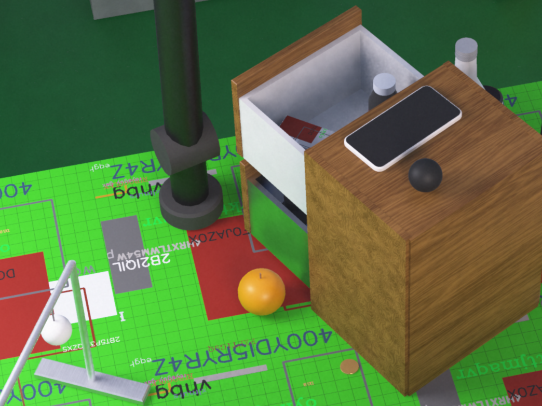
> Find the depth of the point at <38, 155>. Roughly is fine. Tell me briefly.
It's about 4.4 m away.
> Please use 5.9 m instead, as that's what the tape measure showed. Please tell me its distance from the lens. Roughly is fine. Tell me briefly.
From what you told me, 5.9 m.
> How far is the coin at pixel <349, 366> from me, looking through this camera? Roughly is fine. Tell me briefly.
It's 4.1 m away.
